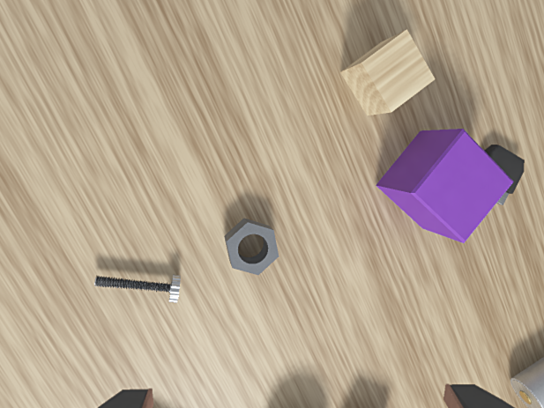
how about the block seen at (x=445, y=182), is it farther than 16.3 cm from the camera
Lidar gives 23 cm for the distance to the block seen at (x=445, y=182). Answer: yes
